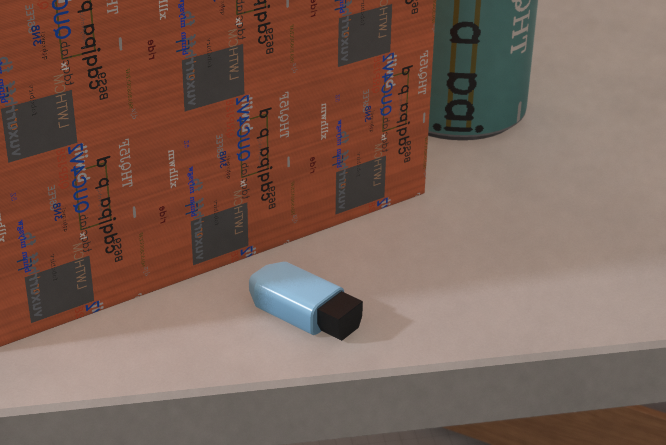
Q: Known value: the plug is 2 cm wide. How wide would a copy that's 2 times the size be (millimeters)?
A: That would be 40 millimetres.
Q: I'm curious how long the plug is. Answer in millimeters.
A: 44 millimetres end to end.
